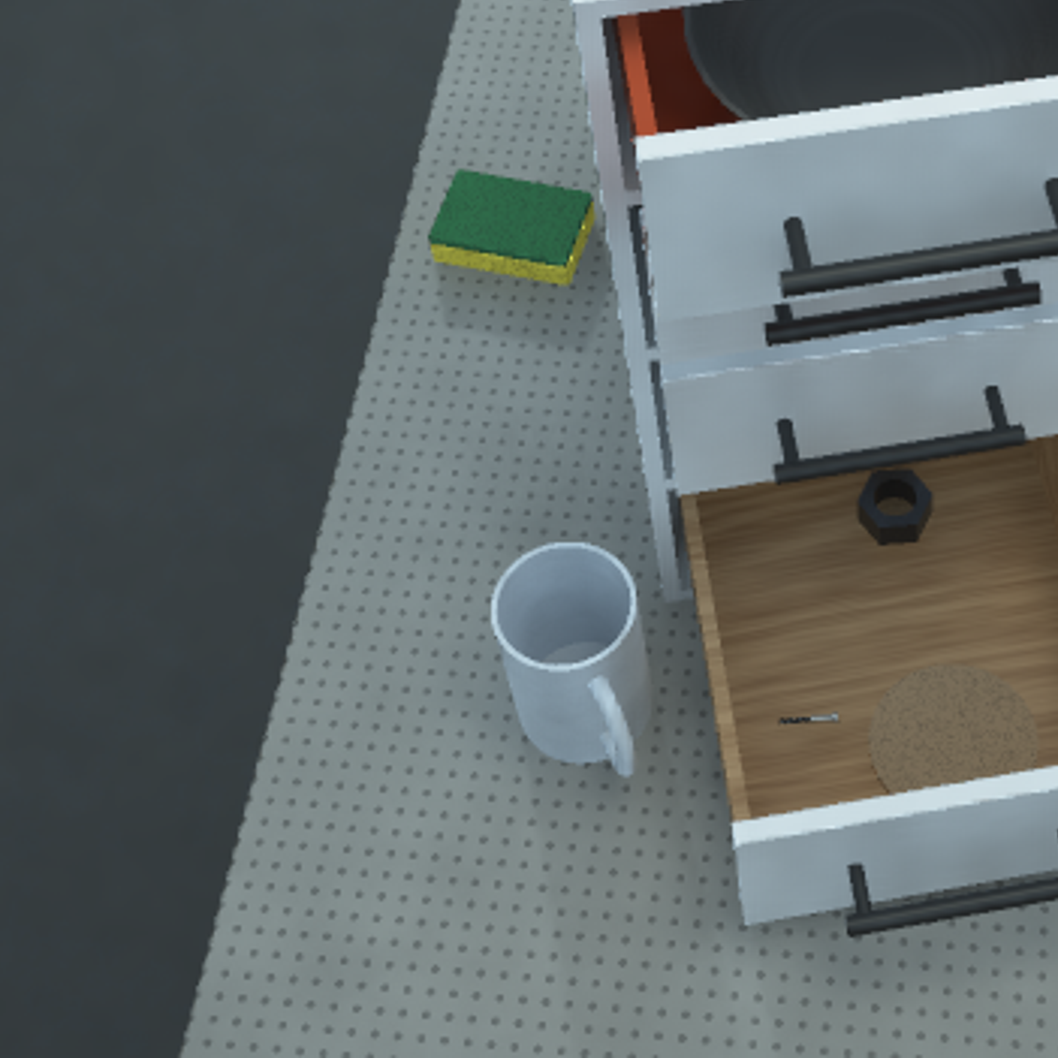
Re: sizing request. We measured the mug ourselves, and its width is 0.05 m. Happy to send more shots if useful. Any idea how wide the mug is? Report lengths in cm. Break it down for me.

Actual span ≈ 5.0 cm (your figure)
There's nothing to calculate: the width is 5.0 cm.
